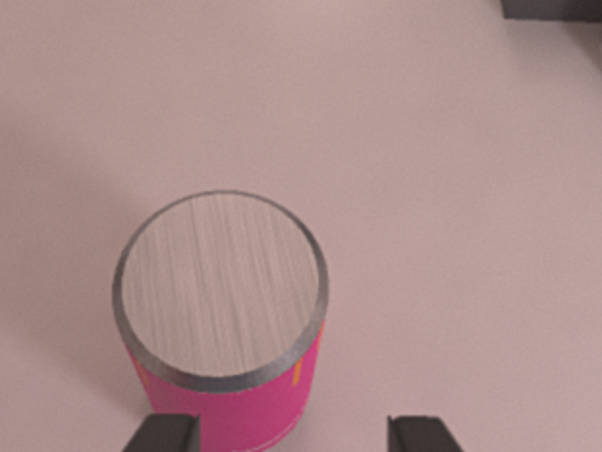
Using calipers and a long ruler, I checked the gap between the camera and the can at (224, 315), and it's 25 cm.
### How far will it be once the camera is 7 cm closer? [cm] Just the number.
18

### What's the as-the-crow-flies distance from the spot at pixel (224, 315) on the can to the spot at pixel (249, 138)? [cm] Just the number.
18.5

